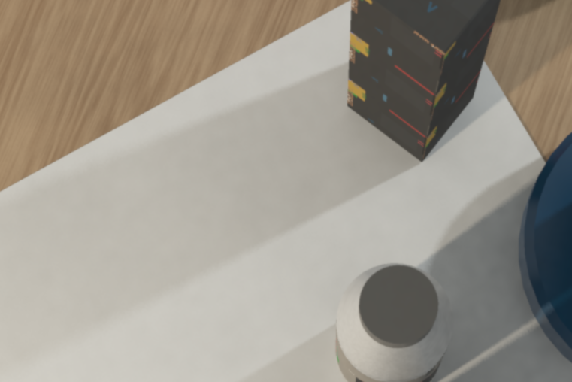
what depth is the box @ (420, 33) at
The scene depth at the box @ (420, 33) is 0.756 m.
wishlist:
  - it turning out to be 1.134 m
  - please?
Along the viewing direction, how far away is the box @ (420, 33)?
The camera sees the box @ (420, 33) at a depth of 0.756 m.
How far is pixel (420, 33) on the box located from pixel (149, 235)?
Taking depth into account, pixel (420, 33) on the box and pixel (149, 235) are 0.219 m apart.
